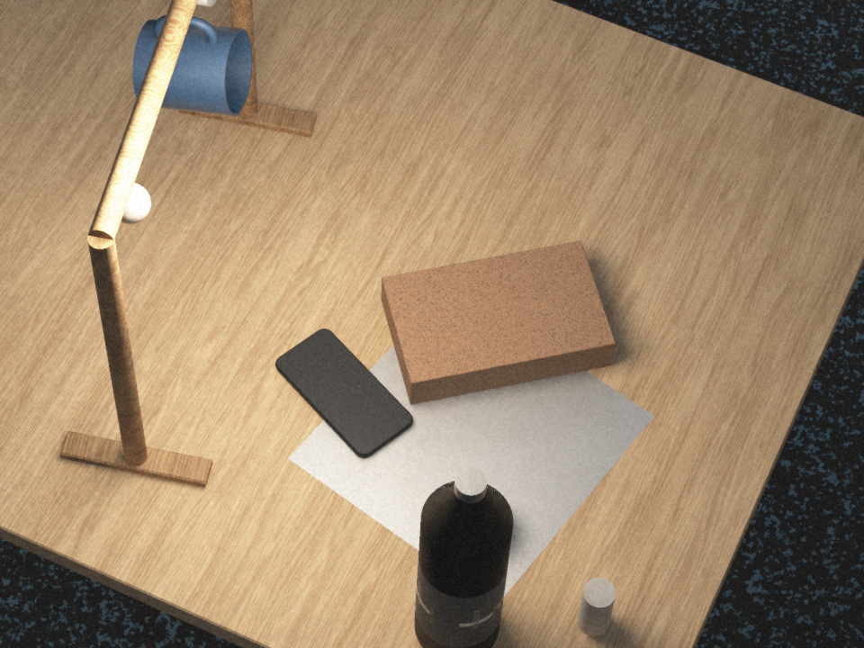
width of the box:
15 centimeters
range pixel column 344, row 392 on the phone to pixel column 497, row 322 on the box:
18 centimeters
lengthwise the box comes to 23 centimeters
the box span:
23 centimeters
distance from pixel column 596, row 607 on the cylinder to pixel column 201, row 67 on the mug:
66 centimeters
